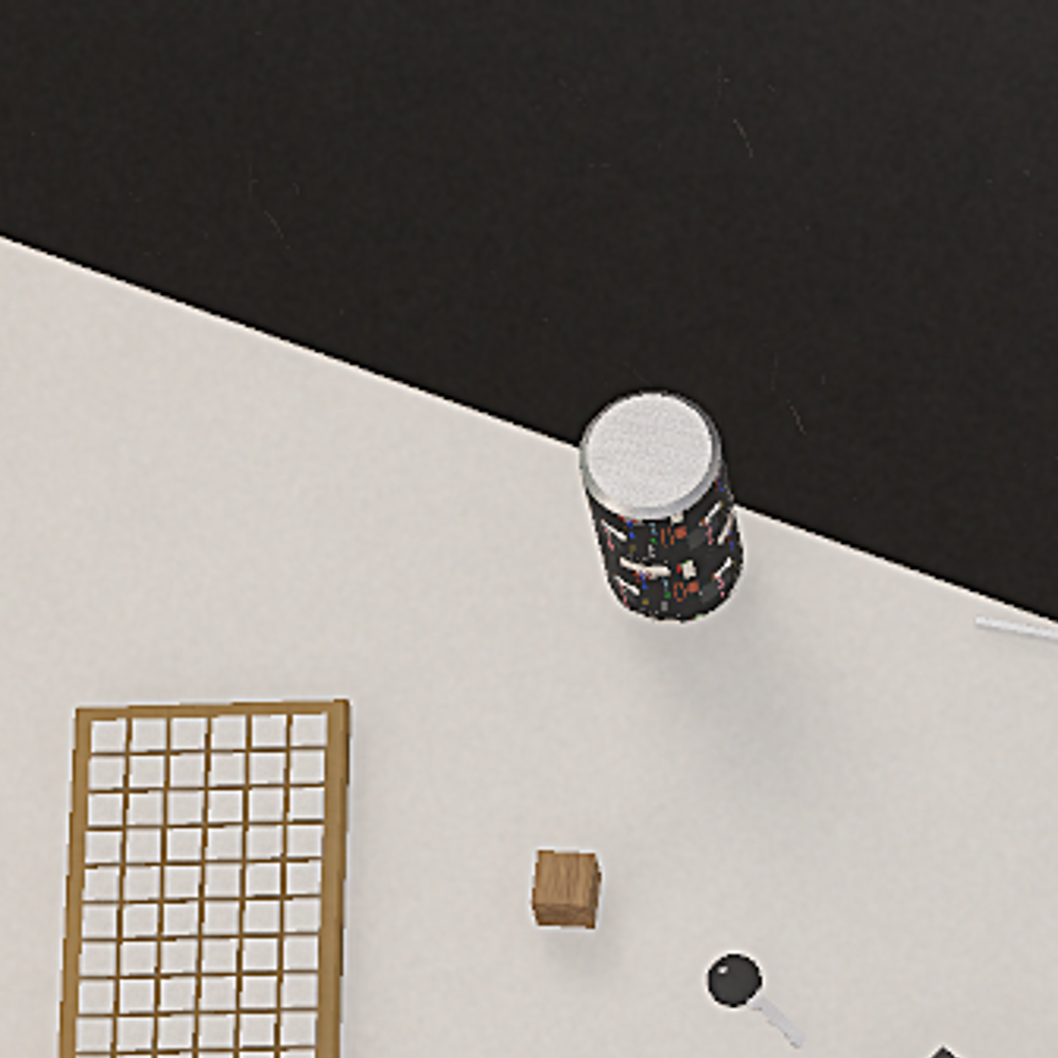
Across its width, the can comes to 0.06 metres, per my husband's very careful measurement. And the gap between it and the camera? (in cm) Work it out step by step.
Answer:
Physical size ≈ 6.0 cm, as given
Edges: (597, 524), (728, 491)
Apparent size = sqrt((728 - 597)^2 + (524 - 491)^2) = 135 px
Focal length ≈ 7310 px
Distance from the camera = focal length * physical size / apparent size = 7310 * 6.0 / 135 = 324.9 cm
